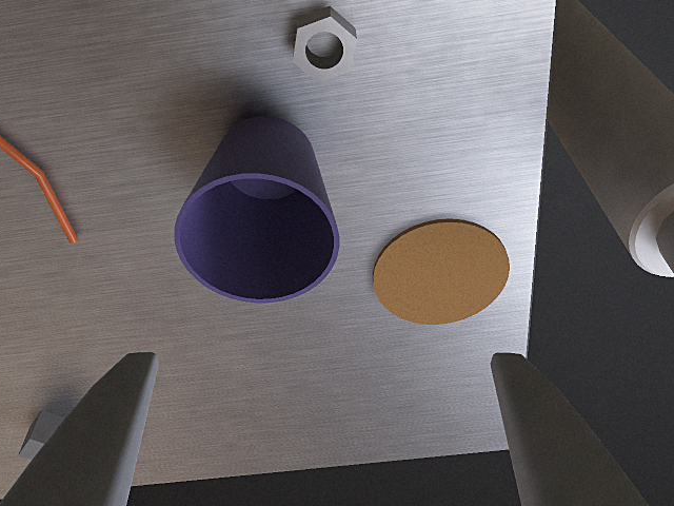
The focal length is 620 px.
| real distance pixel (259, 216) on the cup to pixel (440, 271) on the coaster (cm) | 14.2 |
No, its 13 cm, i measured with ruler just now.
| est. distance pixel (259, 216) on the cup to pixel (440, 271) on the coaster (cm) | 13 |
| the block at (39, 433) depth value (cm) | 49 |
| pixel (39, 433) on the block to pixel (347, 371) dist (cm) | 24.8 |
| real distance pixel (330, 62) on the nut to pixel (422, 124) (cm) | 6.7 |
